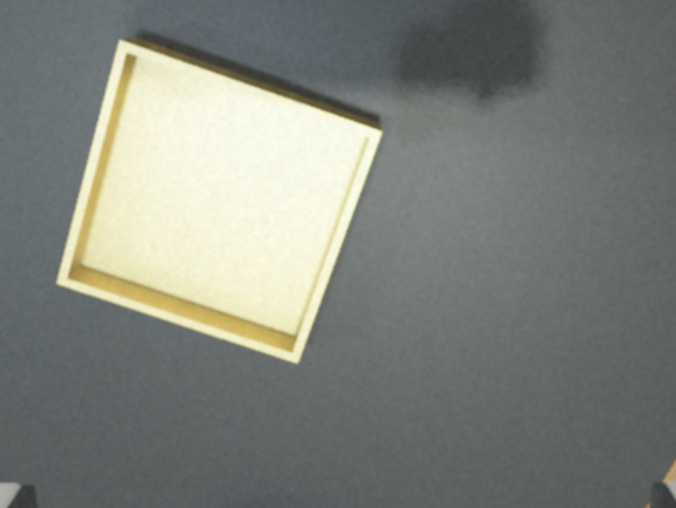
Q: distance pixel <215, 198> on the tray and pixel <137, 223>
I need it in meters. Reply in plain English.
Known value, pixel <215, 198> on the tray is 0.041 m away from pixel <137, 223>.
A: Straight line: 0.041 m.
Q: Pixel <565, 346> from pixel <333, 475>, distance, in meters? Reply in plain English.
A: I get 0.141 m.
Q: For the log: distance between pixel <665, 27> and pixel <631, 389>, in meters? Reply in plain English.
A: Straight line: 0.18 m.
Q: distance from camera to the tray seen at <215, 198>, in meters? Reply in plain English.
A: It's 0.39 m away.
